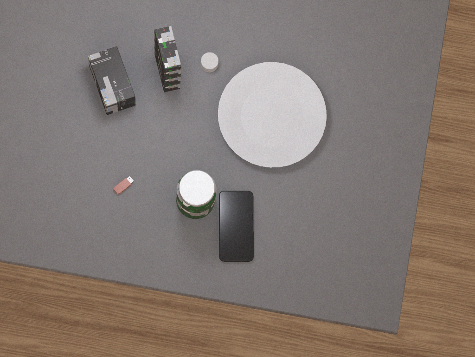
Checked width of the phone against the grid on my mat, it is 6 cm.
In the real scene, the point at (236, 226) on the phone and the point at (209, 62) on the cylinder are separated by 30 cm, point to point.
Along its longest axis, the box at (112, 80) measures 11 cm.
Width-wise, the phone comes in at 6 cm.
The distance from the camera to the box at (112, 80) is 304 cm.
